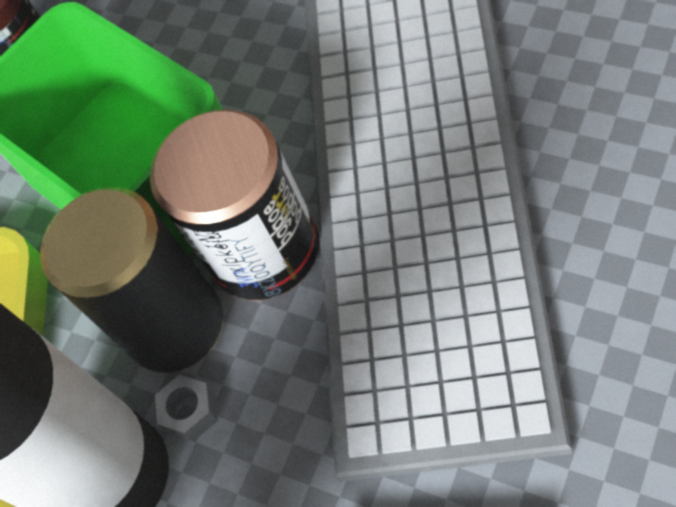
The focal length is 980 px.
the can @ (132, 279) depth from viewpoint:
51 cm
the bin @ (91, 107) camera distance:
72.2 cm
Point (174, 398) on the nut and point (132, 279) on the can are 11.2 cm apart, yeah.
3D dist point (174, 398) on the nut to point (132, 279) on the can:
11.2 cm
